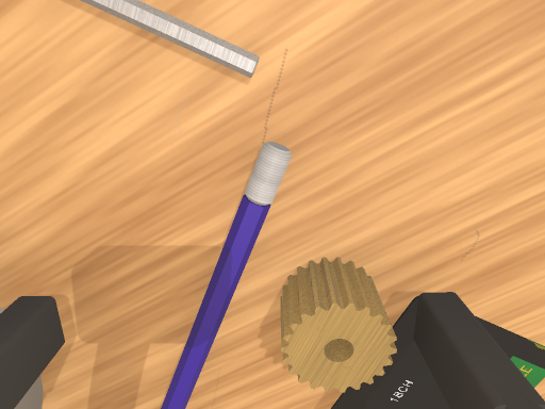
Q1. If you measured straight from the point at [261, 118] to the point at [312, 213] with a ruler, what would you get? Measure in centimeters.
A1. 2.8

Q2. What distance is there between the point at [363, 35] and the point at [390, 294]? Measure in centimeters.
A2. 7

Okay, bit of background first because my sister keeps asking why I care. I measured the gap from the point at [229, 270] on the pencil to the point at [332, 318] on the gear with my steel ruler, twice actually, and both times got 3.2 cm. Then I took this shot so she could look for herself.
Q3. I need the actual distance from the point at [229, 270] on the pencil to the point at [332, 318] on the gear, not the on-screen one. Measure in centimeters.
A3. 3.2

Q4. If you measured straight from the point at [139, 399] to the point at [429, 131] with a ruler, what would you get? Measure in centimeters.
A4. 13.4

